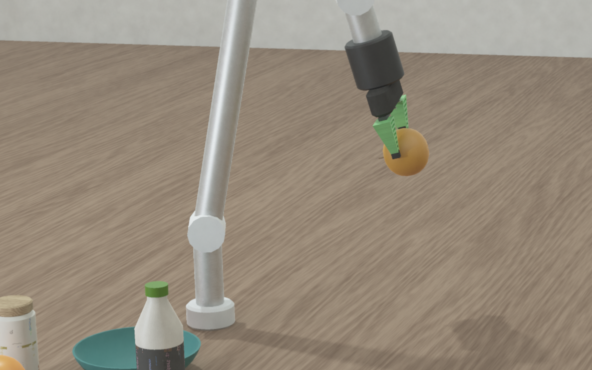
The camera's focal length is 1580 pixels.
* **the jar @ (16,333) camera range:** 2.18 m
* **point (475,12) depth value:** 5.02 m
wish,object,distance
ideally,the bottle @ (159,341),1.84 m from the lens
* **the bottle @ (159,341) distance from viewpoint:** 2.01 m
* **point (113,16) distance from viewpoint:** 5.51 m
